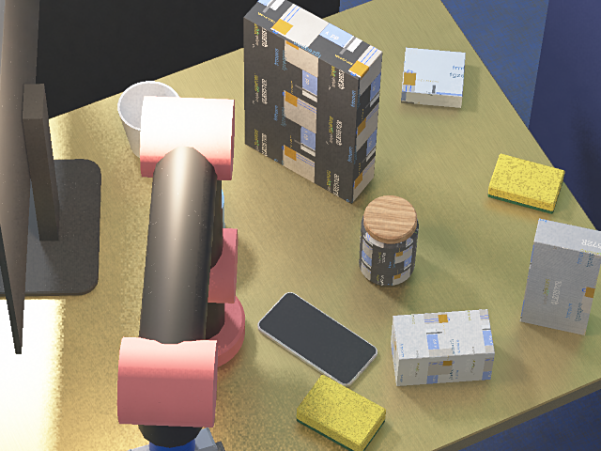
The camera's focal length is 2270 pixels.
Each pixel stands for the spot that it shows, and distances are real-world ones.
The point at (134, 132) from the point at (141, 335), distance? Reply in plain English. It comes to 0.65 m.
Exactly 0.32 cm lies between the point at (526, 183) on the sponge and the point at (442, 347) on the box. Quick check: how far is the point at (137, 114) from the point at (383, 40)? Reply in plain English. Roughly 0.38 m.
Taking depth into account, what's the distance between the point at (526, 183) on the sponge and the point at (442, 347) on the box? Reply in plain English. I think there's been a mix-up: it looks like 0.32 m, not 0.32 cm.
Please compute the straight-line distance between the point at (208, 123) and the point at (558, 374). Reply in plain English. ~0.67 m
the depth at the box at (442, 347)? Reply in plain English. I'd estimate 2.89 m.
